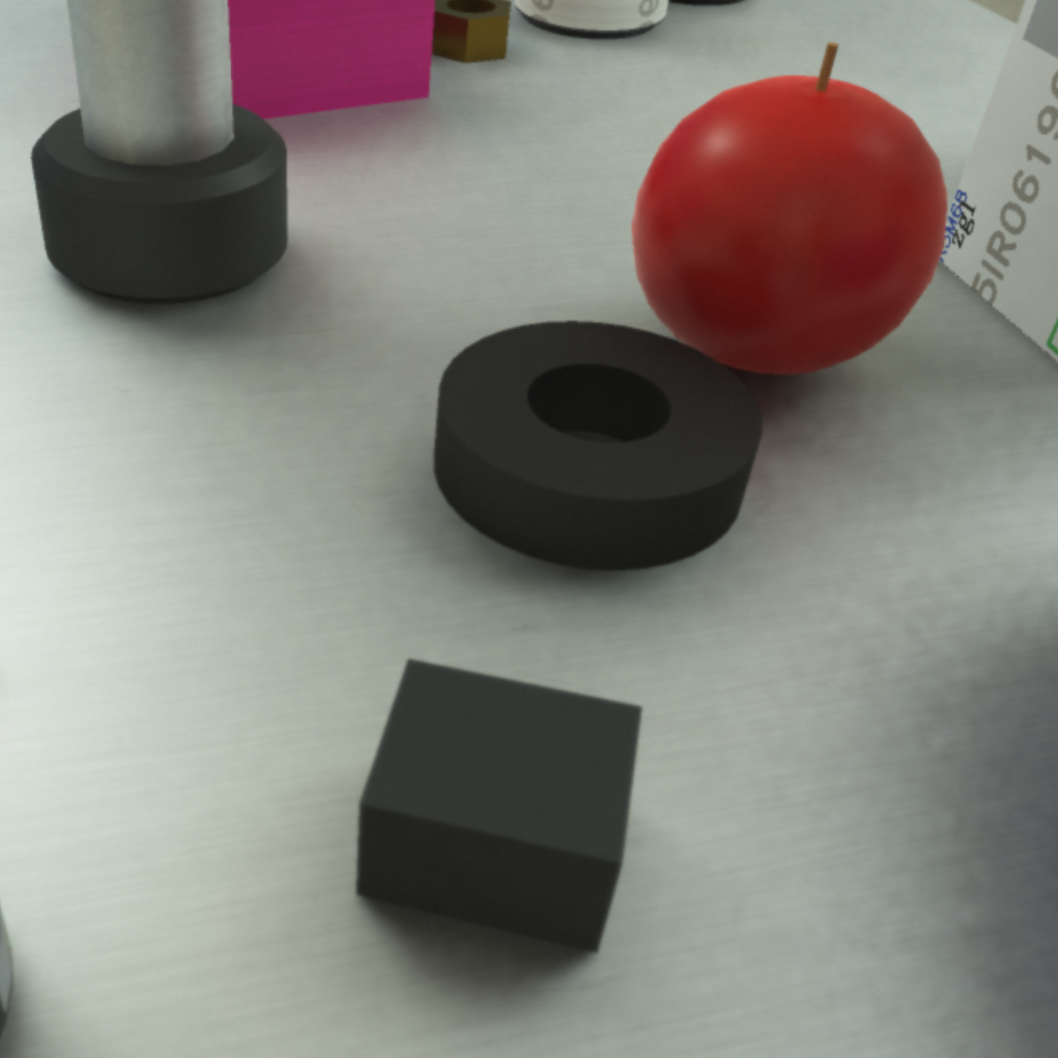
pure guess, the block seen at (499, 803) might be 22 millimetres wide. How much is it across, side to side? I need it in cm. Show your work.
Distance ≈ 18.2 cm
Opposite edges: (370, 769), (626, 831)
Span in the image = √((626 - 370)² + (831 - 769)²) = 263 px
Focal length ≈ 1220 px
Physical span = distance × span in the image / focal length = 18.2 × 263 / 1220 = 3.9 cm
